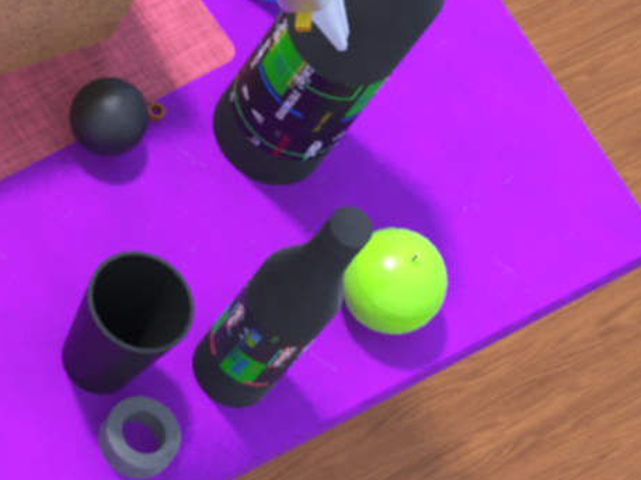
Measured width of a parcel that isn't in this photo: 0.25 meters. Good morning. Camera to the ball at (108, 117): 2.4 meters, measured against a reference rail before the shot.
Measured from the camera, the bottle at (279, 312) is 2.28 meters away.
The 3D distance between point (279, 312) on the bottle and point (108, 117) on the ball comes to 0.22 meters.
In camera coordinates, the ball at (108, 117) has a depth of 2.4 meters.
